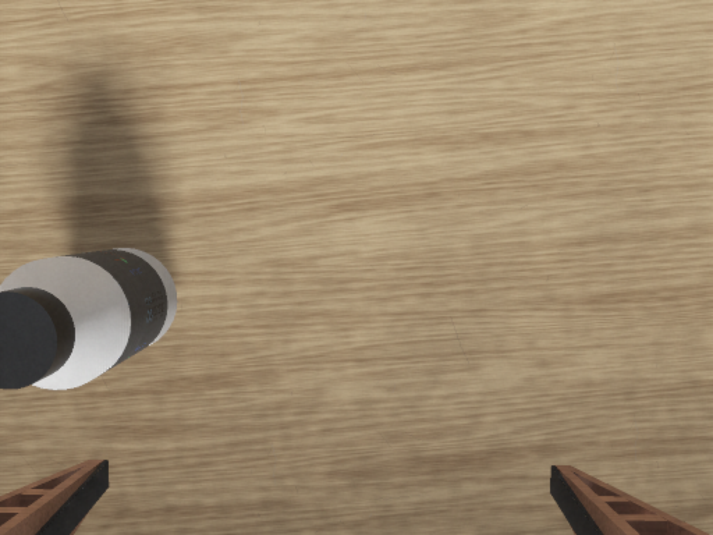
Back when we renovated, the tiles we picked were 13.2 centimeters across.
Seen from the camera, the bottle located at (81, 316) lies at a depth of 22.8 centimeters.
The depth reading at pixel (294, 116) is 30.6 centimeters.
